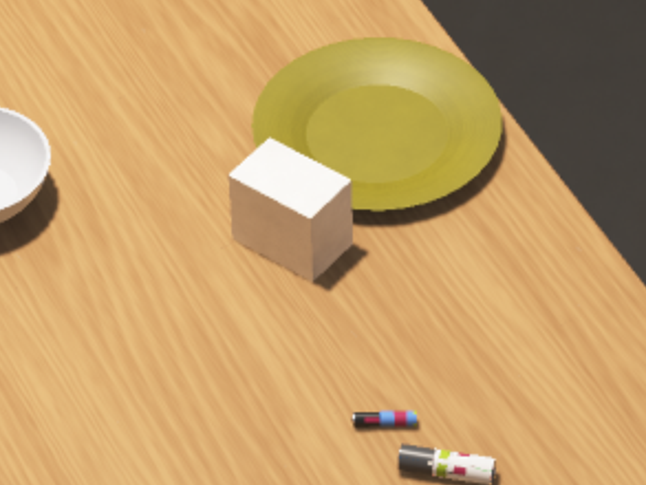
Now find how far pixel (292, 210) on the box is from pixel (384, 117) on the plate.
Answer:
0.18m.
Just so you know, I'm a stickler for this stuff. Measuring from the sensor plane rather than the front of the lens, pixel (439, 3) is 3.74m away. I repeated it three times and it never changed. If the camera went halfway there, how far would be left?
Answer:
1.87m.
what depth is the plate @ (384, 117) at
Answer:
2.65m.
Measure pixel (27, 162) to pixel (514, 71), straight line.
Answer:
1.14m.
